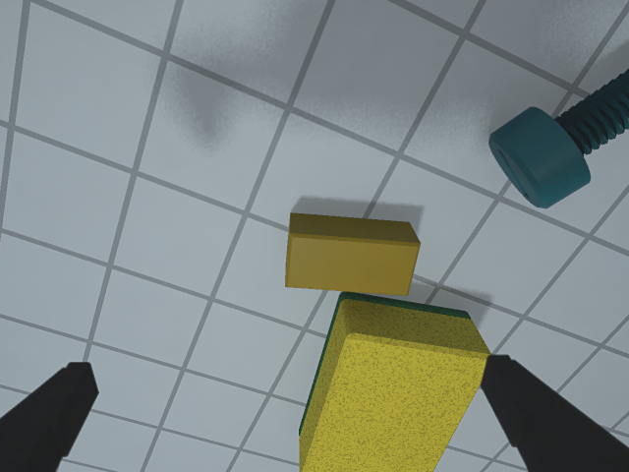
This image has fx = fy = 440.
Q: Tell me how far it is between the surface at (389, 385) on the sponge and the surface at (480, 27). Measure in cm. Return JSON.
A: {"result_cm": 16.2}
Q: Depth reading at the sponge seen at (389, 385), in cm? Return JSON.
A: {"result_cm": 21.3}
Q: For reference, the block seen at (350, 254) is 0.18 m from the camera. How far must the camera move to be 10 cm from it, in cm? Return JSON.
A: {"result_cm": 8}
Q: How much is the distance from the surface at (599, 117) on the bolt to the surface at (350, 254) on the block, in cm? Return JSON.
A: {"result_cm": 10}
